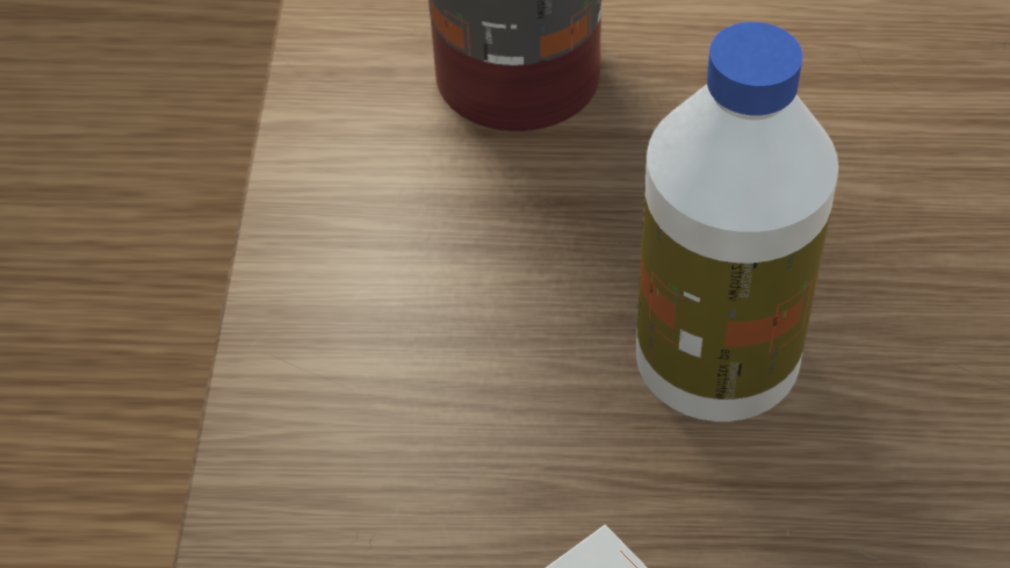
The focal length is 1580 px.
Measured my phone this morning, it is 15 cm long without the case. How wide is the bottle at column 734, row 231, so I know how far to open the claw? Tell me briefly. The true width of the bottle at column 734, row 231 is 6.4 cm.
